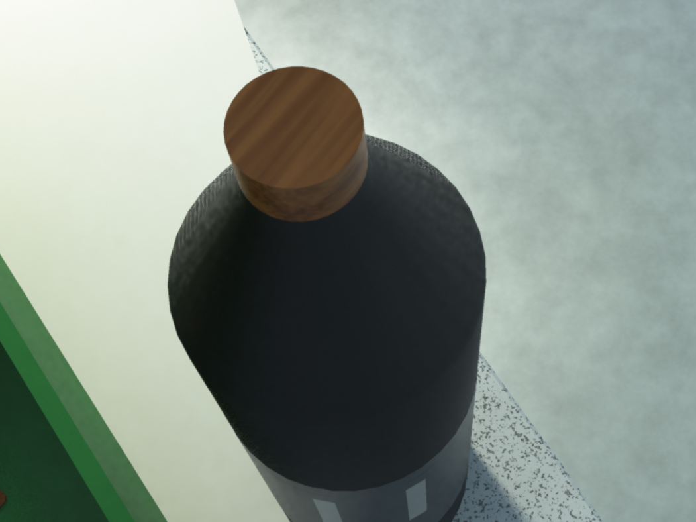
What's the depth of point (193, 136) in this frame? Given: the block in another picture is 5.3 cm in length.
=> about 60.7 cm
